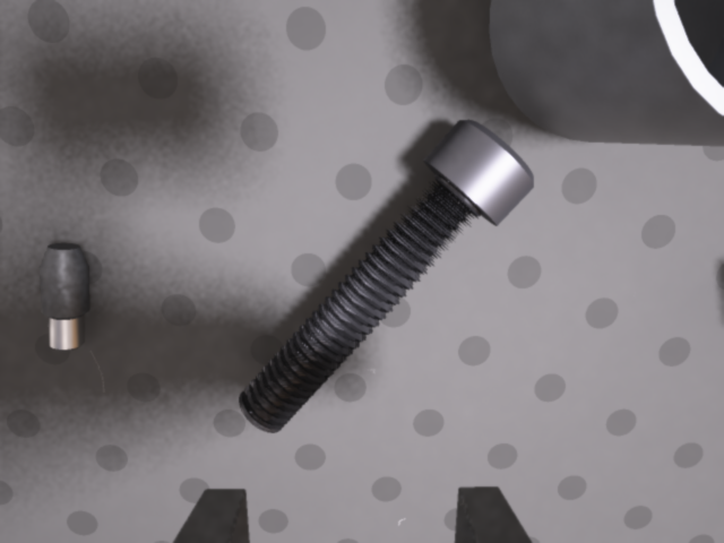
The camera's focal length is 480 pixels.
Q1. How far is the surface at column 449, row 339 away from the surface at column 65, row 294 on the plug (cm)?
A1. 13.4 cm

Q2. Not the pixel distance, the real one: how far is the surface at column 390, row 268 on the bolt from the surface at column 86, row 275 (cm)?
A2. 10.3 cm

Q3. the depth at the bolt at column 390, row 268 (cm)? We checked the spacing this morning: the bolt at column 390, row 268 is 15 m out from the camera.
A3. That 15 m doesn't fit this picture. I'd estimate 14.9 cm.

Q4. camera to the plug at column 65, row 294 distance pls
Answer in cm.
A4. 15.7 cm

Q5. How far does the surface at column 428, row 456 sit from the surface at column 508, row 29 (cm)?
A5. 15.7 cm

